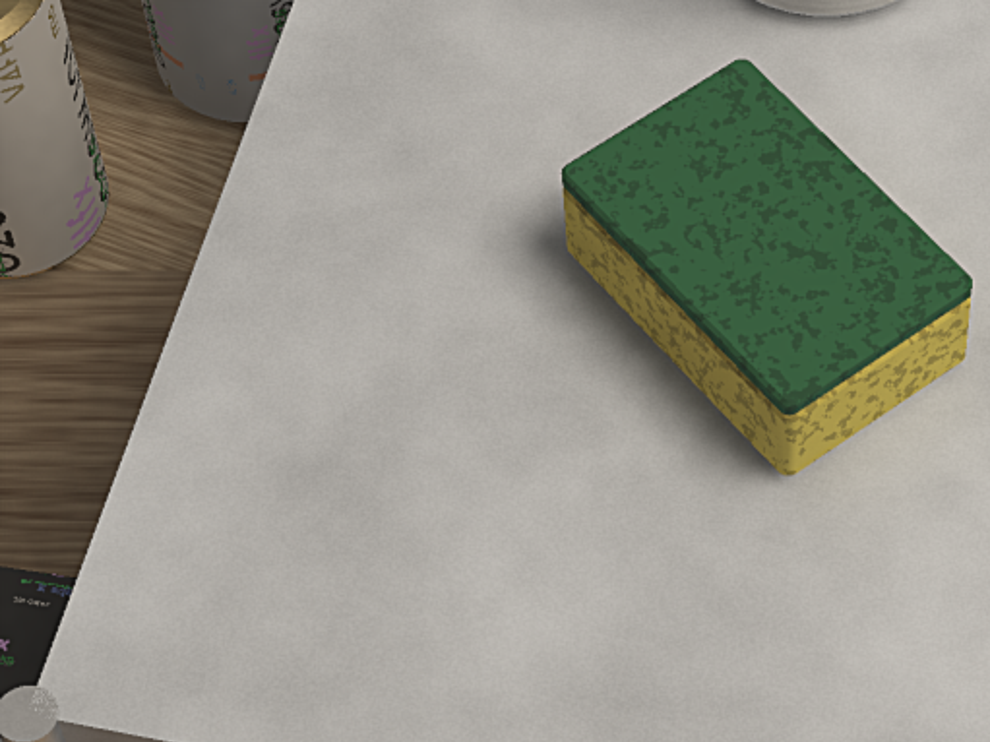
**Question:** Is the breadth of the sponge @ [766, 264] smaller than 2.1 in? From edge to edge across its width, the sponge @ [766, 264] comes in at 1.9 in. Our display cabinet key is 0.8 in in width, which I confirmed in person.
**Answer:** yep

